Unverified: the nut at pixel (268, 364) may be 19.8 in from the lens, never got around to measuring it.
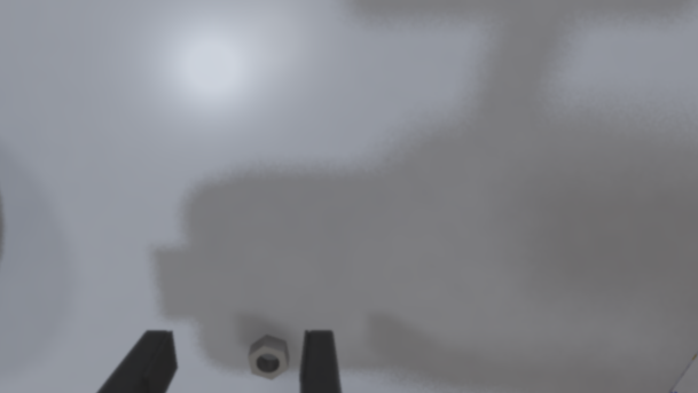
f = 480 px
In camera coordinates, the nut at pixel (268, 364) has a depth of 5 in.
